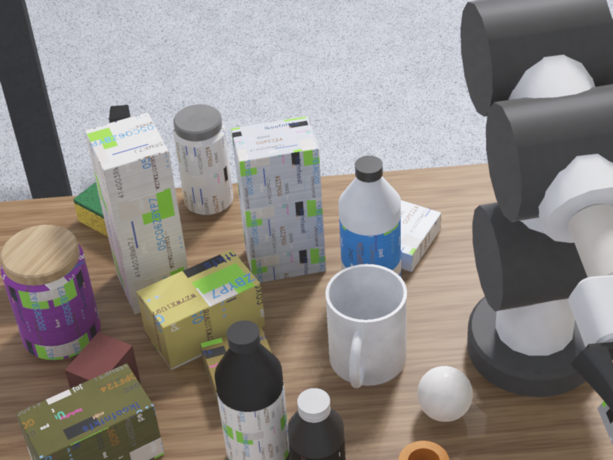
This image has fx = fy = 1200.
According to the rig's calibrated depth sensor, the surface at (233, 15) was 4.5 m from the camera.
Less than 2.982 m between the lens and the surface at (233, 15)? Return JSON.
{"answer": false}
